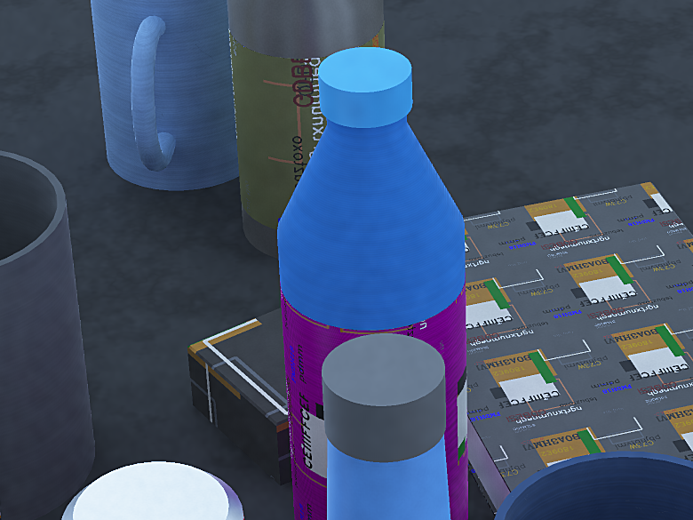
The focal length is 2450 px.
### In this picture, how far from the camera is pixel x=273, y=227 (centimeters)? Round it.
105 centimetres

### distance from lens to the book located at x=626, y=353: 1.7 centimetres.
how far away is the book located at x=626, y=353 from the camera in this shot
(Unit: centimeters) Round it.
It looks closer to 95 centimetres, so I'd double-check that 1.7 centimetres.

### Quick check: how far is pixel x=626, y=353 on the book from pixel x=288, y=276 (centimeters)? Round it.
19 centimetres

